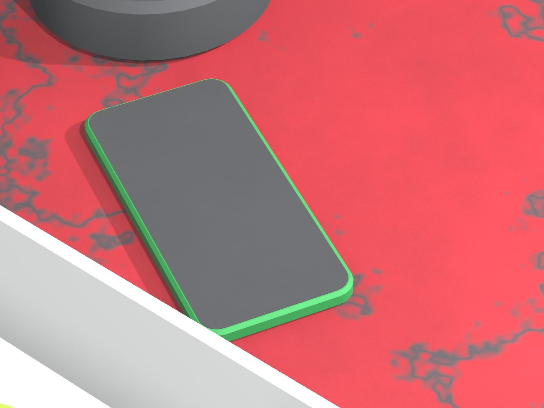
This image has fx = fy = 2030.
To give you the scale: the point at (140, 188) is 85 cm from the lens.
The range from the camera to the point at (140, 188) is 85 cm.
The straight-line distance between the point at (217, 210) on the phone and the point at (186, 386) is 13 cm.
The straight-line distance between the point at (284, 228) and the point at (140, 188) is 6 cm.
